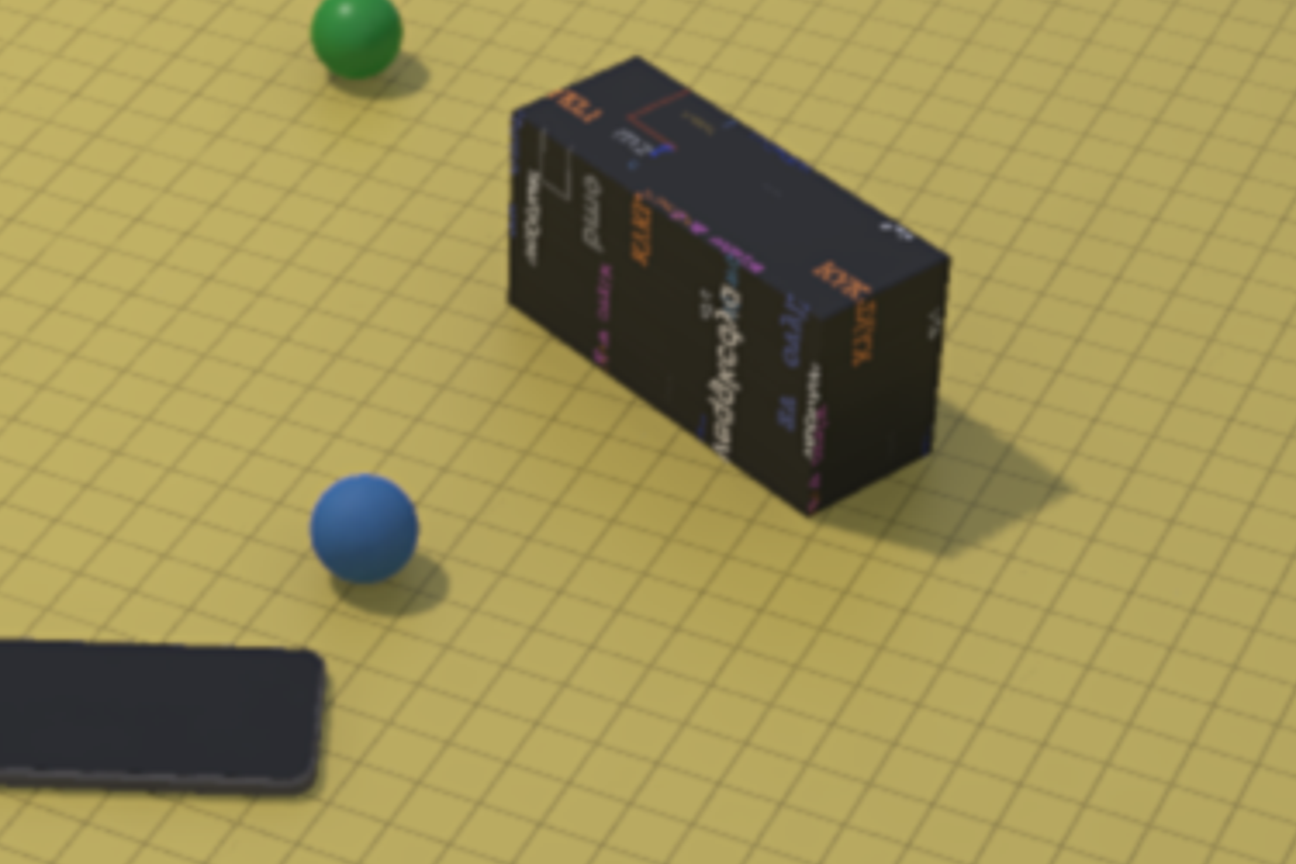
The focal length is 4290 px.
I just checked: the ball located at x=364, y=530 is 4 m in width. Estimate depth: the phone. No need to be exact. 149 cm
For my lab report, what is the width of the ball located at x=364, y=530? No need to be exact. It looks closer to 4 cm, so I'd double-check that 4 m.
